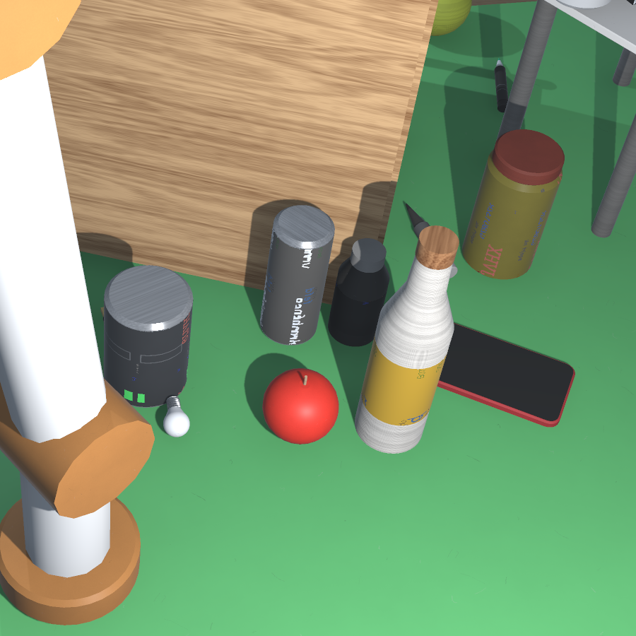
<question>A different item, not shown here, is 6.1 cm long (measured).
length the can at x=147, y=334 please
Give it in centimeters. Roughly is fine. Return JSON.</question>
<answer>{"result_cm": 13}</answer>
